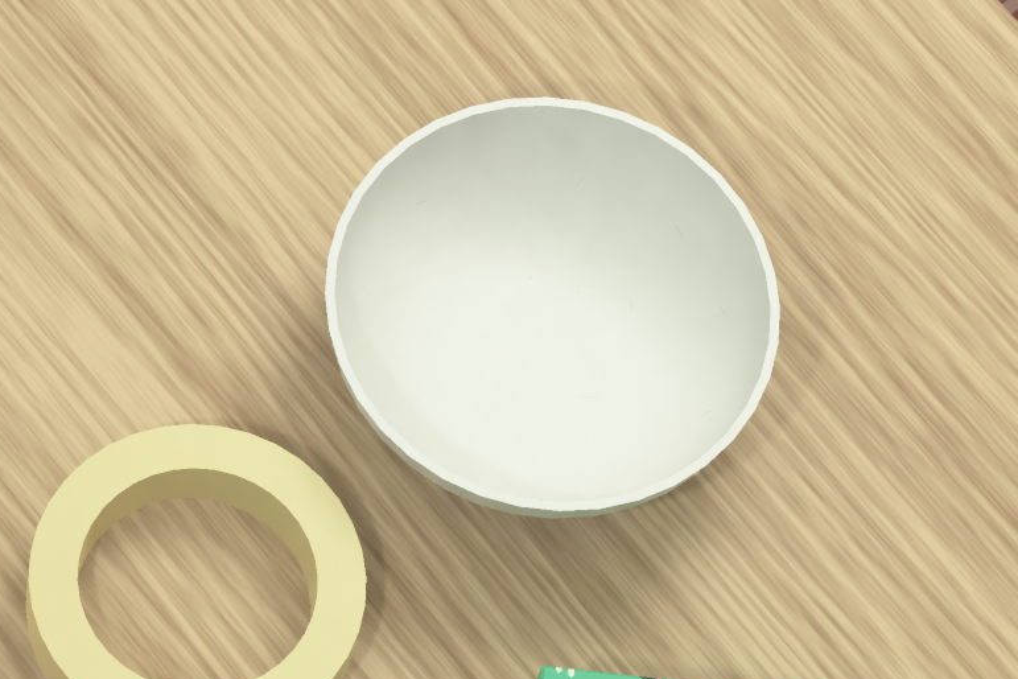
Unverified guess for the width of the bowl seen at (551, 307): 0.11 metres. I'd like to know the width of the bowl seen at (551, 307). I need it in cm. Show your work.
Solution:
Distance ≈ 154.0 cm
Edge pixels: (326, 307), (779, 307)
Size in the image = 779 − 326 = 453 px
Focal length ≈ 4810 px
Physical size = distance × size in the image / focal length = 154.0 × 453 / 4810 = 14.5 cm
